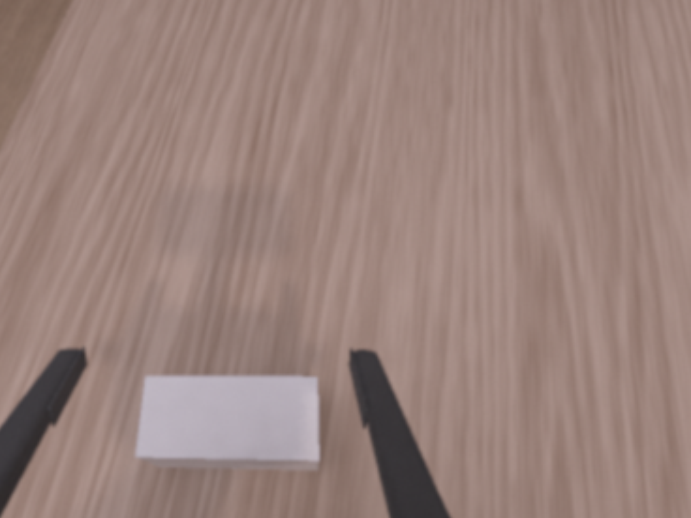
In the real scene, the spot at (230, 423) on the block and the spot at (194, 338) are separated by 78 millimetres, point to point.
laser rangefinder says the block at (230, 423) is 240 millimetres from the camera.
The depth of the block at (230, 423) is 240 millimetres.
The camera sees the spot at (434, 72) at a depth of 410 millimetres.
